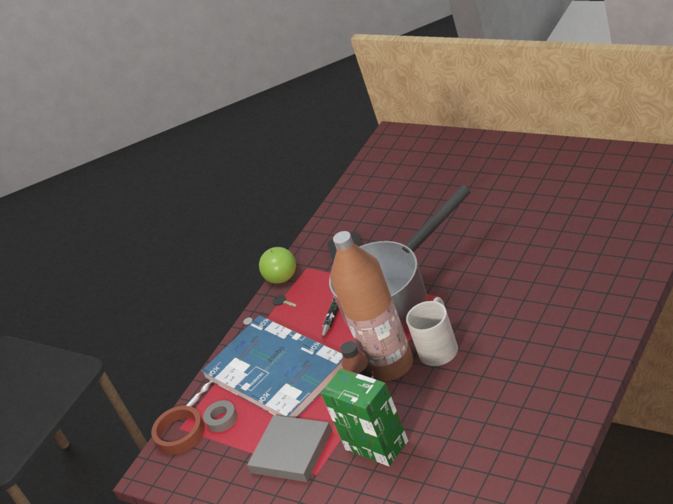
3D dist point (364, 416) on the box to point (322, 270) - 56 centimetres
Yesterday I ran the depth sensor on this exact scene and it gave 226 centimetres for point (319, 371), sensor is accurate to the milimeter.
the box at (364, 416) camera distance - 200 centimetres
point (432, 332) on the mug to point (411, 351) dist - 10 centimetres
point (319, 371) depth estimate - 226 centimetres
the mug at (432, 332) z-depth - 216 centimetres
